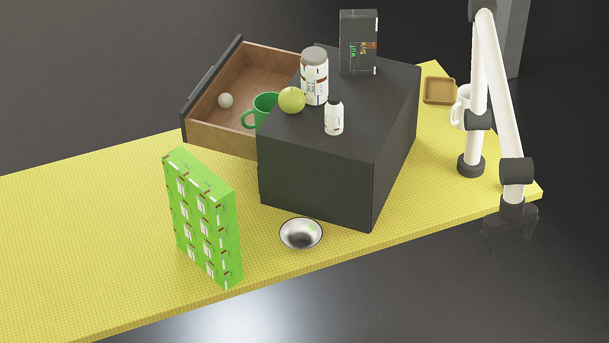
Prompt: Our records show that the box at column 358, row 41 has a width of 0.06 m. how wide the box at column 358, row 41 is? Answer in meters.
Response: 0.06 m

